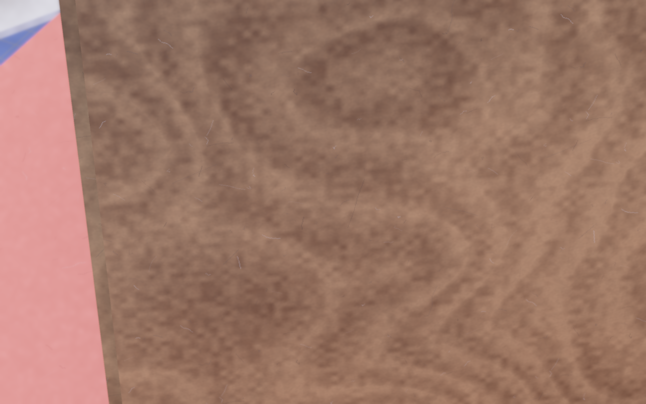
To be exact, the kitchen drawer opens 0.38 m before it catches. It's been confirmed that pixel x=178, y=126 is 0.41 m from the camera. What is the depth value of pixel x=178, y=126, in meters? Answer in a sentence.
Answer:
The depth is 0.41 m.
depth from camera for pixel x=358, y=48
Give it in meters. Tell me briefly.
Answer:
0.4 m from the camera.
